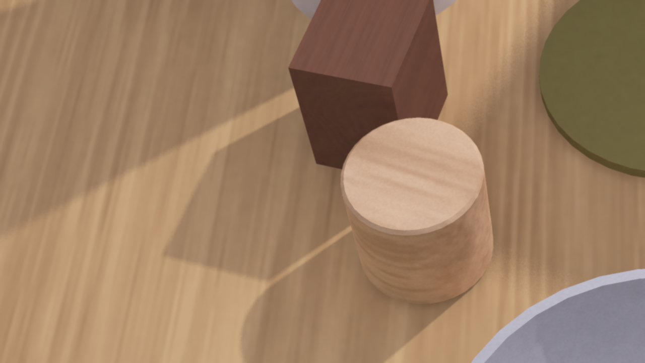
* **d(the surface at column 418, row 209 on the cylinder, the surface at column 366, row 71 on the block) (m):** 0.05
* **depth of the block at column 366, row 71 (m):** 0.43
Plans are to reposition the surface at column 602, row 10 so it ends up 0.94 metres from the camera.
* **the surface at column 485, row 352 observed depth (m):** 0.38
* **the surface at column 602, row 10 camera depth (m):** 0.49
